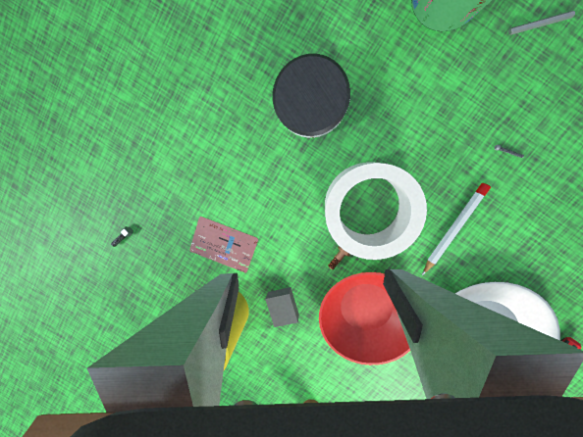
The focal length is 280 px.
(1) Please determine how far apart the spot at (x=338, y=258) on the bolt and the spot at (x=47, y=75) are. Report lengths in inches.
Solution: 17.5 inches
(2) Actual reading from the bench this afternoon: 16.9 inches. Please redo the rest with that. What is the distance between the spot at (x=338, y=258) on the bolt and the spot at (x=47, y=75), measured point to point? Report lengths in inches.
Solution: 16.9 inches
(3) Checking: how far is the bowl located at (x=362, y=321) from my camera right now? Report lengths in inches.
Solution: 14.6 inches
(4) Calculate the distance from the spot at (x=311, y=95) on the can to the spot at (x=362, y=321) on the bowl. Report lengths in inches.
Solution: 11.2 inches
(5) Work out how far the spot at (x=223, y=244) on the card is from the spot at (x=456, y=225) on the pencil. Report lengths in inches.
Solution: 11.2 inches
